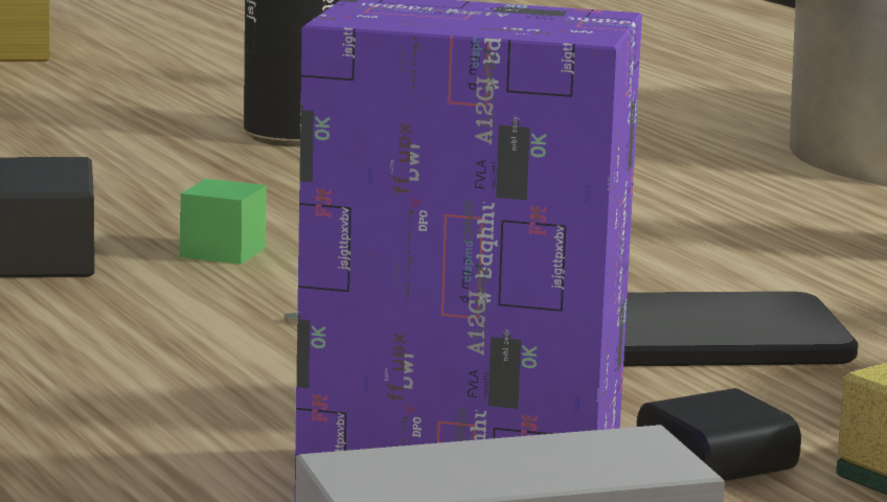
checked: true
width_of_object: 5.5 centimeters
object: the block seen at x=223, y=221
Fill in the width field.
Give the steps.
True size: about 5.5 cm (as stated)
No estimate is needed, so the answer is 5.5 cm.
